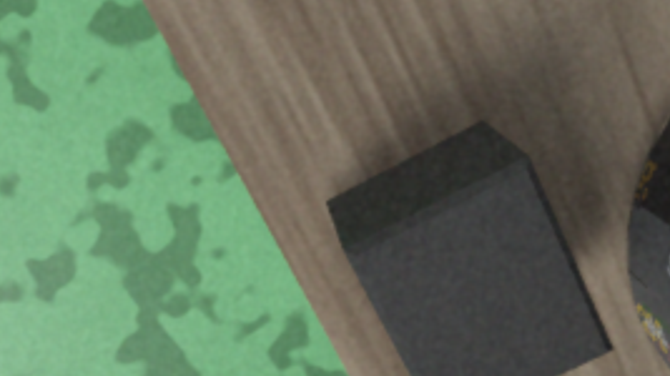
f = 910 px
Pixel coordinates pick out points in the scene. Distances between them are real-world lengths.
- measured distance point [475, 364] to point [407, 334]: 0.01 m
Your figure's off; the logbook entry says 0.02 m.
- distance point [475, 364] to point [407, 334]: 0.02 m
